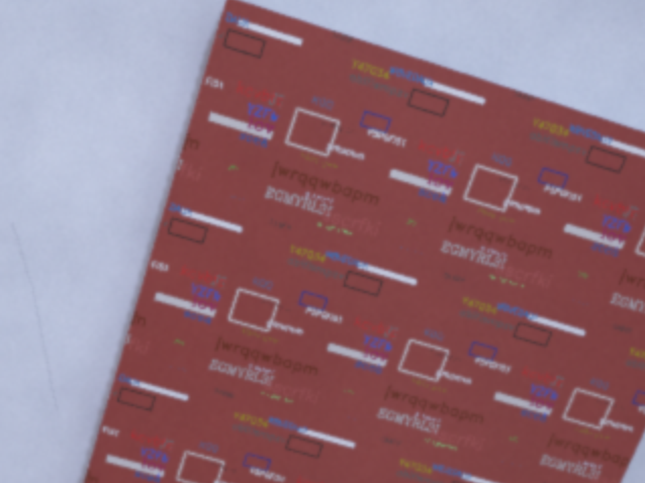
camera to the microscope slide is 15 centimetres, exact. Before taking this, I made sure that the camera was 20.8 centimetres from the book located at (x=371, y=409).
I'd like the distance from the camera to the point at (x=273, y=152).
around 19.4 centimetres
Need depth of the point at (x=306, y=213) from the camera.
around 19.7 centimetres
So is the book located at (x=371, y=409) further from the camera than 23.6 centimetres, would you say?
no
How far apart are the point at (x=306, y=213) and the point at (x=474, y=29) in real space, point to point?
around 5.8 centimetres
